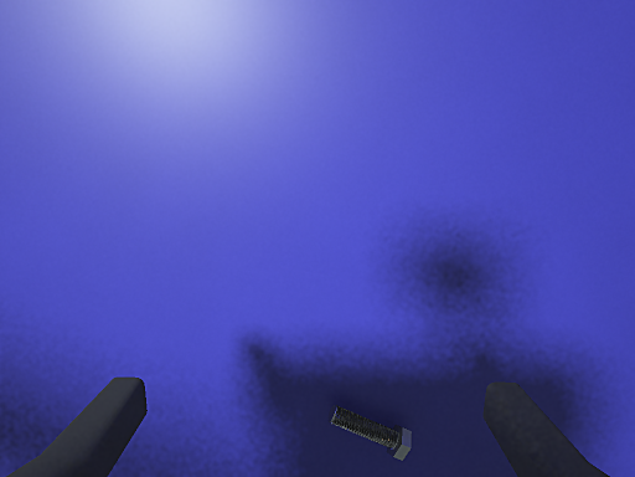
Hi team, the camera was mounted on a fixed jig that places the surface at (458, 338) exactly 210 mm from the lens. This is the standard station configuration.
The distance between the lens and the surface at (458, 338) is 210 mm.
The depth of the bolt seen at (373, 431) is 210 mm.
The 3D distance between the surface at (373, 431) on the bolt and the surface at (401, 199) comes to 117 mm.
